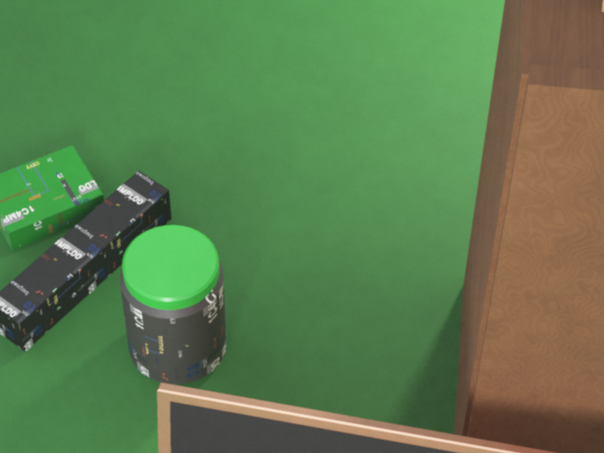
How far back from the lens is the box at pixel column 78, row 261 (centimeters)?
137.2
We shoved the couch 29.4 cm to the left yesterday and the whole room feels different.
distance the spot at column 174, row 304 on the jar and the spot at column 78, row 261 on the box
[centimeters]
14.8
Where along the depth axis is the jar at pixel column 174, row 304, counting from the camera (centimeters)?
125.8
